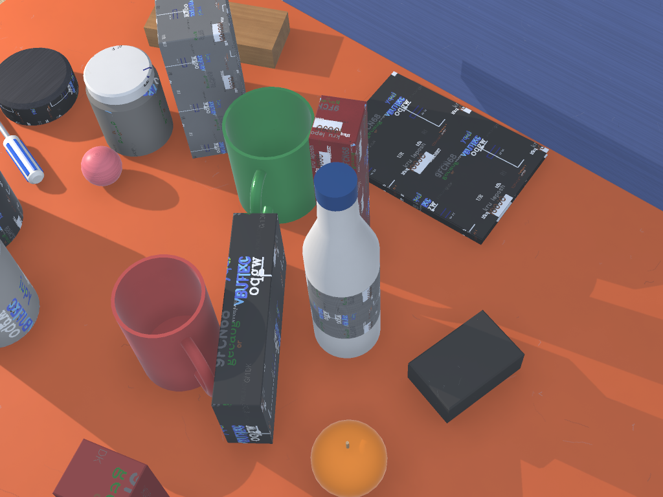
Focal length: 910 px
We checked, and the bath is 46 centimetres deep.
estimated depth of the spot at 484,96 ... 138.4 centimetres.
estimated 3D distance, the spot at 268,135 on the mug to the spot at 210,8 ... 14.2 centimetres.
